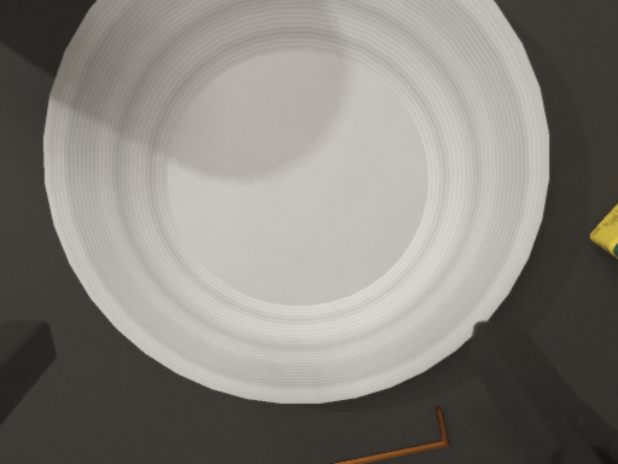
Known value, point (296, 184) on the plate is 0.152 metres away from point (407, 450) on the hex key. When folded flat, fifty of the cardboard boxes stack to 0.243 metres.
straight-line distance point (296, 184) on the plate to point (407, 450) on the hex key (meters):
0.152
